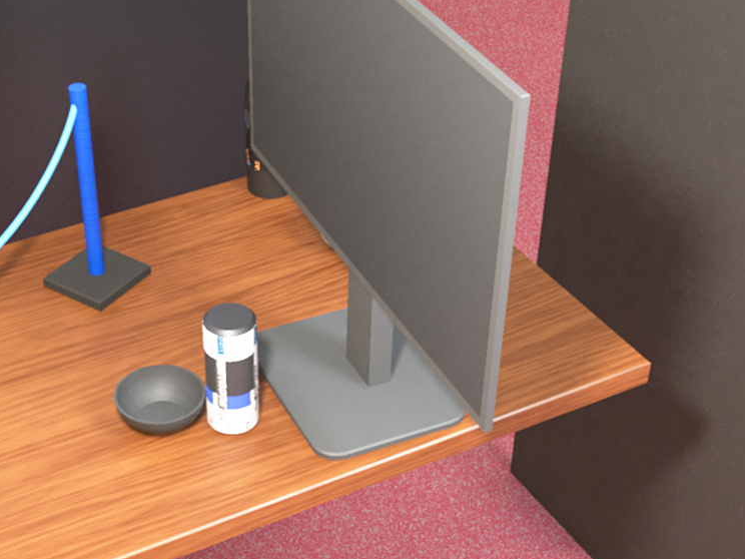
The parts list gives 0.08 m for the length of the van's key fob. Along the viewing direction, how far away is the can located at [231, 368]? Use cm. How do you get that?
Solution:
Physical size ≈ 13.9 cm
Edge pixels: (229, 302), (232, 434)
Apparent size = √((232 − 229)² + (434 − 302)²) = 132 px
Focal length ≈ 1450 px
Depth = focal length × physical size / apparent size = 1450 × 13.9 / 132 = 152.7 cm
